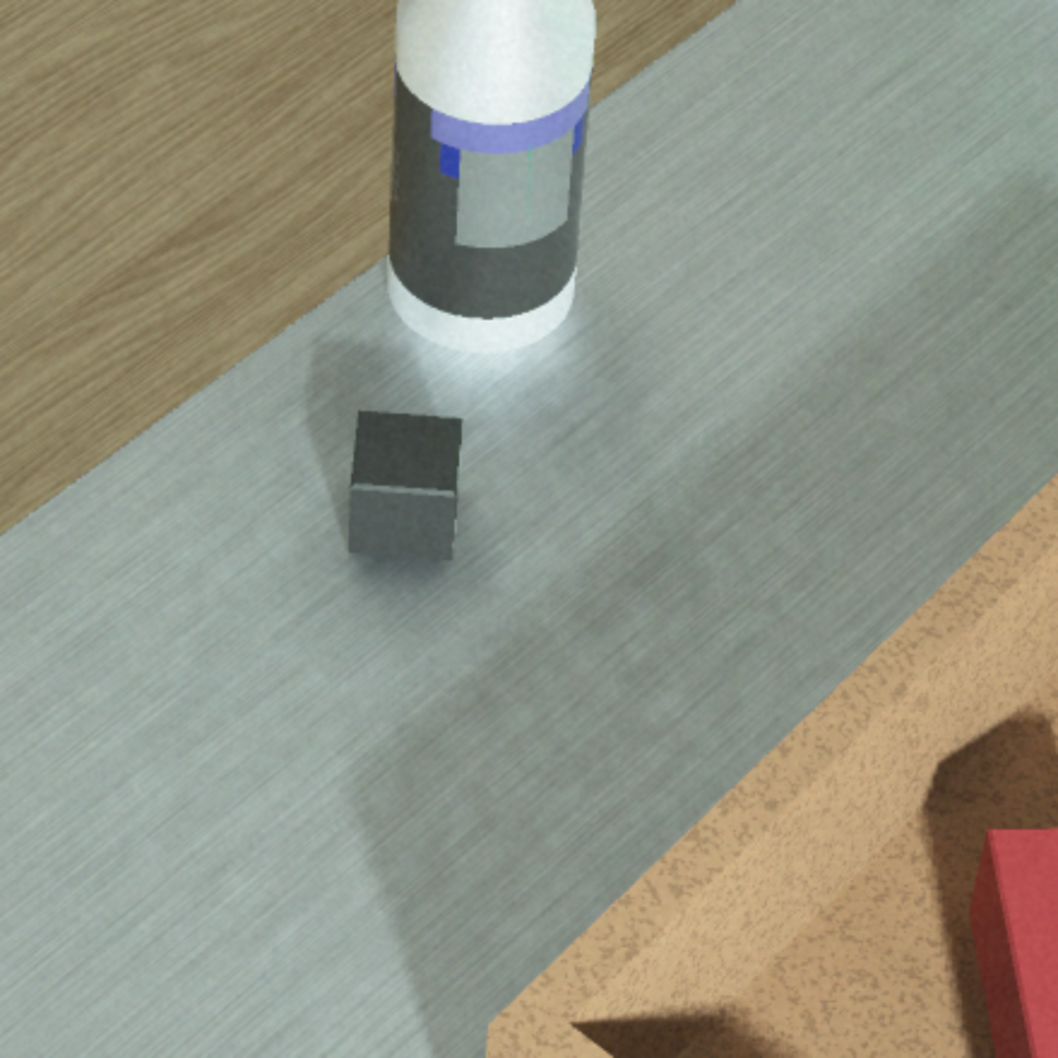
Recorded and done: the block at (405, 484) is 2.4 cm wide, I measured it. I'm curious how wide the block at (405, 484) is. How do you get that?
Physical size: about 2.4 cm (from the question)
There's nothing to calculate: the width is 2.4 cm.
